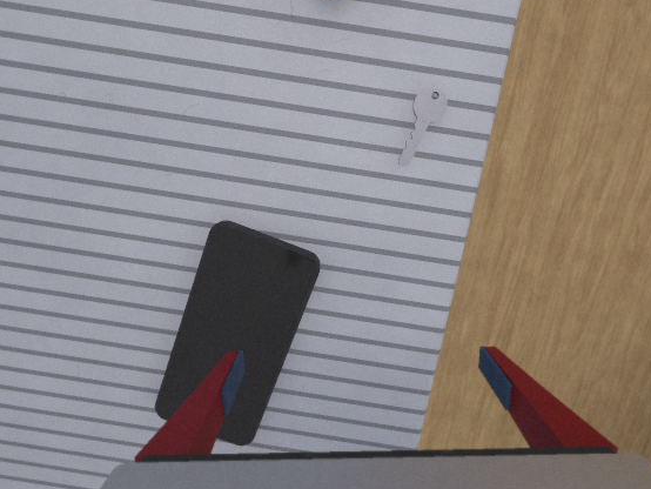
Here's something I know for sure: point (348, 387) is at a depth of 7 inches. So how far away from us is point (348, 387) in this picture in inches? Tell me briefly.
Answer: Based on your figure, 7 inches.
